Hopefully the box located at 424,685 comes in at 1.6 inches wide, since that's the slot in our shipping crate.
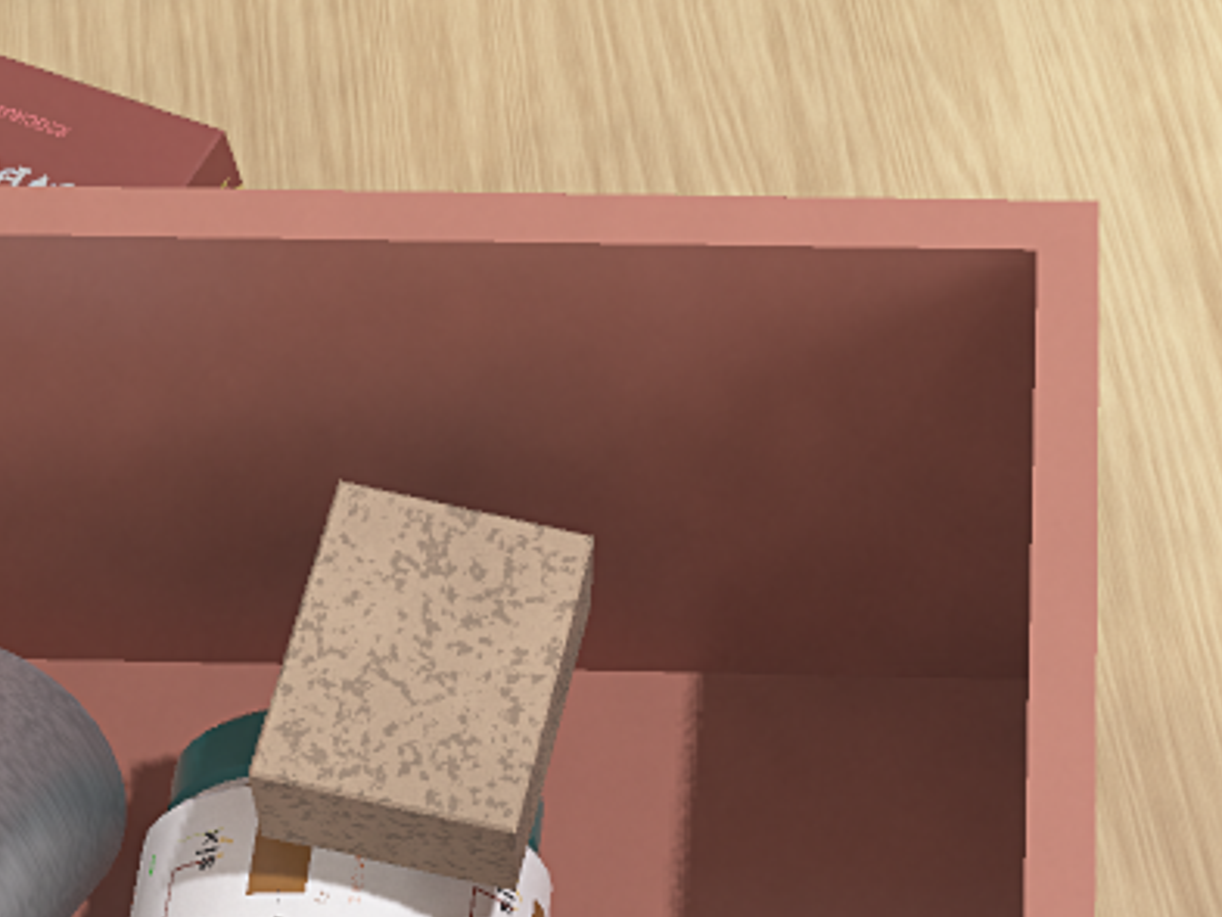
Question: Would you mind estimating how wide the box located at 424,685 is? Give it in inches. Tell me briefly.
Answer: Roughly 2.1 inches.

